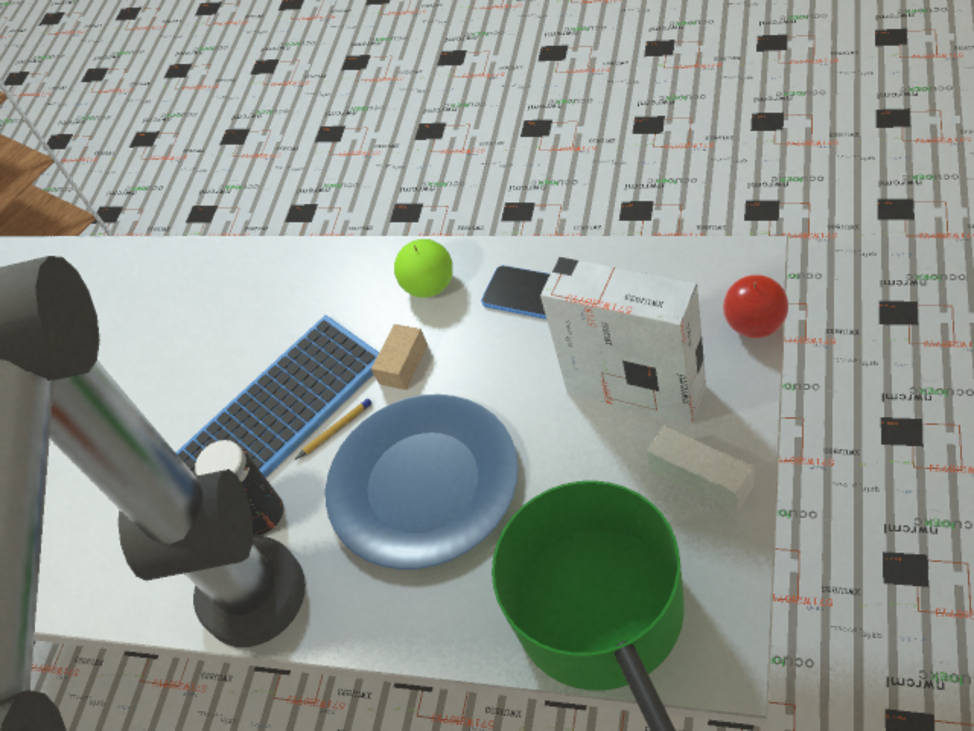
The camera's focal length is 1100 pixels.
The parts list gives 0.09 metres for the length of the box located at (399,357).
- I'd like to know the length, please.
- 0.09 metres
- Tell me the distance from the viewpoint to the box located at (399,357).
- 1.56 metres
